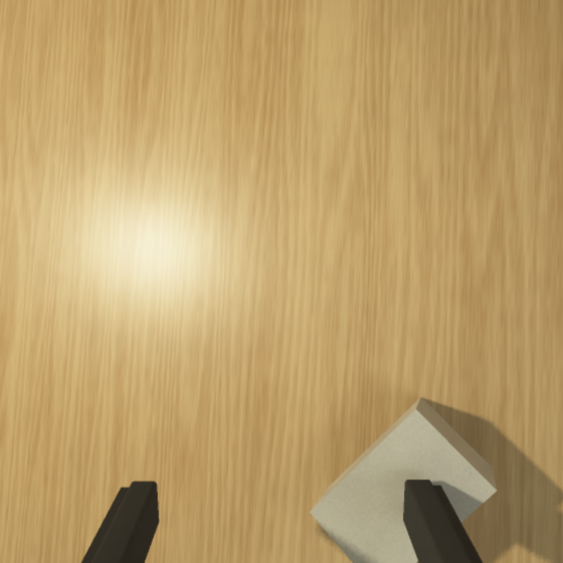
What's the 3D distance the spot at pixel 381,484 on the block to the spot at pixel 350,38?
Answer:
7.1 inches
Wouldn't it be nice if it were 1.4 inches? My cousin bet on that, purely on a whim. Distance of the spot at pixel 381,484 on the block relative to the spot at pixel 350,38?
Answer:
7.1 inches
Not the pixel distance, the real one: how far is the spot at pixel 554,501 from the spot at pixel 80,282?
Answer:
8.9 inches
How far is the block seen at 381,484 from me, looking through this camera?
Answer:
6.8 inches
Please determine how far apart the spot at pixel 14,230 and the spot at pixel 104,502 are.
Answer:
5.9 inches
